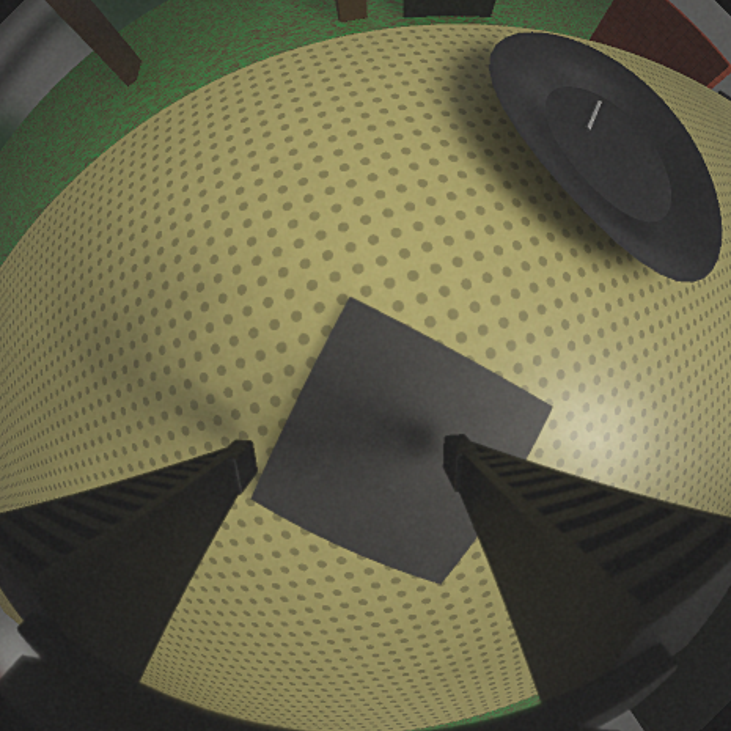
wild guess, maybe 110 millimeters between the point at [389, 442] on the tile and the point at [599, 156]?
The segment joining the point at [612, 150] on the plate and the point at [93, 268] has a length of 325 millimeters.
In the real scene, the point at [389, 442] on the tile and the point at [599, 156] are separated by 196 millimeters, point to point.
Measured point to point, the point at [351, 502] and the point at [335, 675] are 145 millimeters apart.
